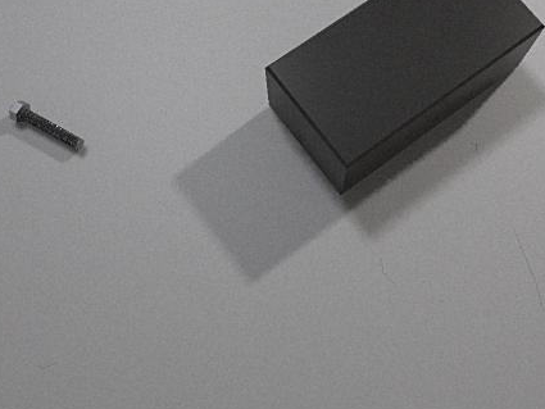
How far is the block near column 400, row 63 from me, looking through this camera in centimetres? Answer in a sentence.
The block near column 400, row 63 is at a depth of 24.2 centimeters.
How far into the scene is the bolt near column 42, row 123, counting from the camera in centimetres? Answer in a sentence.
The bolt near column 42, row 123 sits 27.3 centimeters from the camera.
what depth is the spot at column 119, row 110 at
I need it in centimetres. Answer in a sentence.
The camera sees the spot at column 119, row 110 at a depth of 27.9 centimeters.
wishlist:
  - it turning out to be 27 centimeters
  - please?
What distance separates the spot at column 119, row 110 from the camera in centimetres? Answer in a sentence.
Measured from the camera, the spot at column 119, row 110 is 27.9 centimeters away.
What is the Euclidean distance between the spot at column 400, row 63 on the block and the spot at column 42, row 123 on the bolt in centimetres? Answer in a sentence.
From the spot at column 400, row 63 on the block to the spot at column 42, row 123 on the bolt it is 14.4 centimeters.
